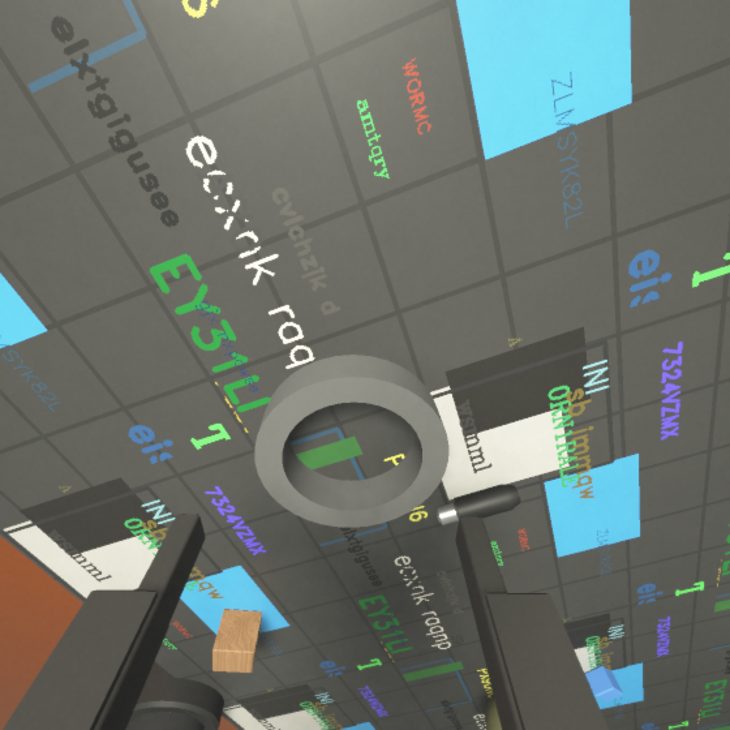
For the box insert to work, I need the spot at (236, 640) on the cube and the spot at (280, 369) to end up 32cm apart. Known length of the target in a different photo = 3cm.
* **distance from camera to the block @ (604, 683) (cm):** 36
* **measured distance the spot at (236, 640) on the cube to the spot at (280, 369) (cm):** 22
